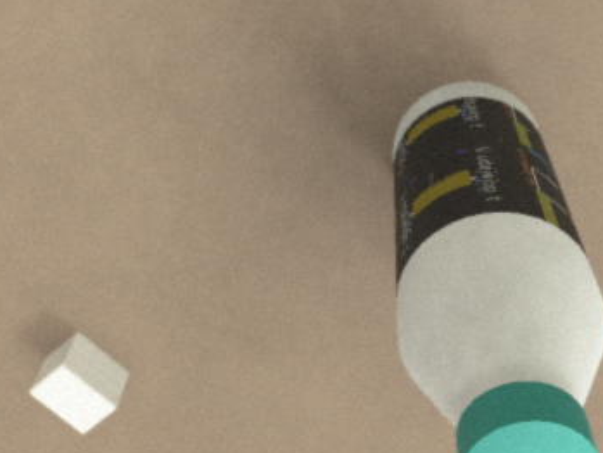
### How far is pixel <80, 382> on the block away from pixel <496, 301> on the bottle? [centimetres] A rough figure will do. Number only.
21

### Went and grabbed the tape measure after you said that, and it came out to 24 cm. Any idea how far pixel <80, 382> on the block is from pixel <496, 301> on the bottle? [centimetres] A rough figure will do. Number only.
24

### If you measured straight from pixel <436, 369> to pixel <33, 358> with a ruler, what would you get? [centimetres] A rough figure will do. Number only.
26

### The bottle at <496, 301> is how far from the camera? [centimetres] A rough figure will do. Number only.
25

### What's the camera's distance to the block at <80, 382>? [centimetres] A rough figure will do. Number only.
43

